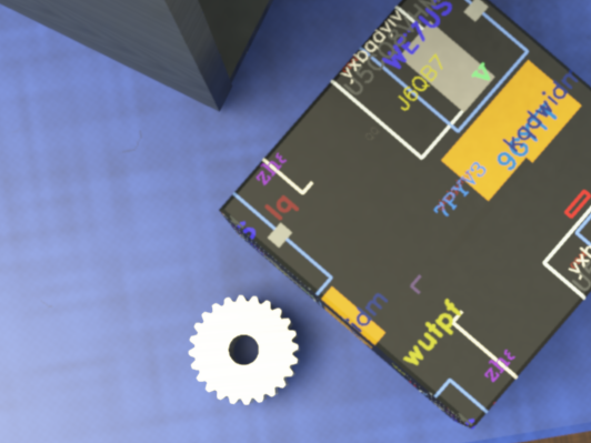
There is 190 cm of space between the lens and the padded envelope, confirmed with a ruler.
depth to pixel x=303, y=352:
40.6 cm
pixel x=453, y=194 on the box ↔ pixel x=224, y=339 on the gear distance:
6.9 cm
